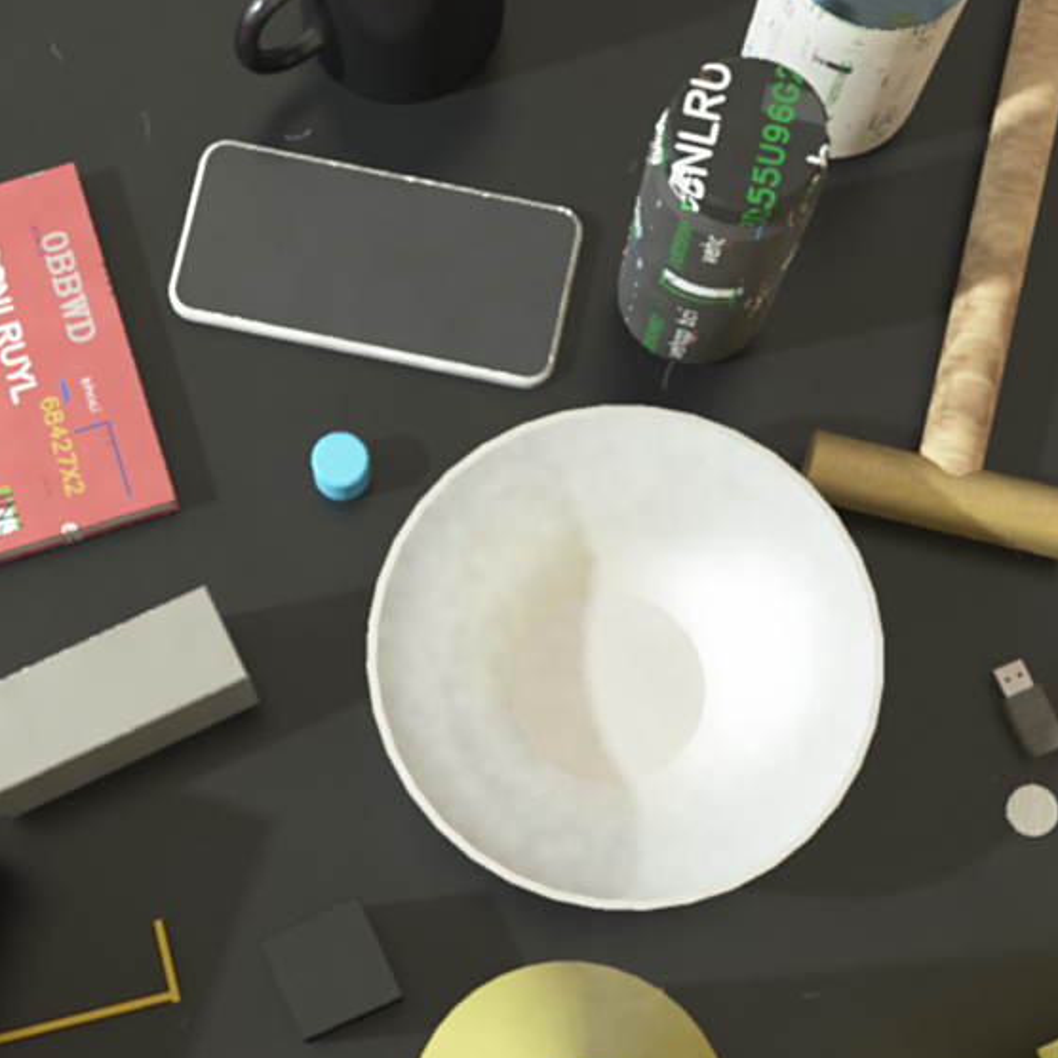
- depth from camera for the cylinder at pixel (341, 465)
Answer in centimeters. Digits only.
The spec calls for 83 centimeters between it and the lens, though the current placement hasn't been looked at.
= 79.5
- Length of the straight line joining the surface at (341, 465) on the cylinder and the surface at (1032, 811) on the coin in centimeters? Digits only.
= 30.5
